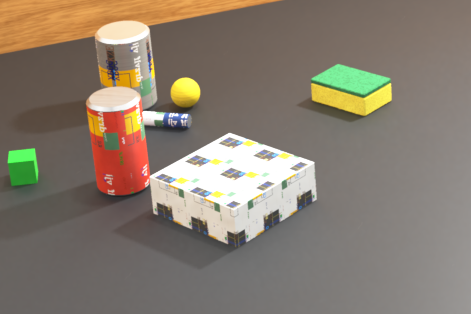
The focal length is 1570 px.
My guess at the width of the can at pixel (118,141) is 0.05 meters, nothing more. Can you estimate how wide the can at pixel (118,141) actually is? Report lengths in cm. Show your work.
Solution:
Depth: about 189.9 cm
Edge pixels: (92, 145), (145, 138)
Size in the image = sqrt((145 - 92)^2 + (145 - 138)^2) = 53 px
Actual size = depth * size in the image / focal length = 189.9 * 53 / 1570 = 6.4 cm
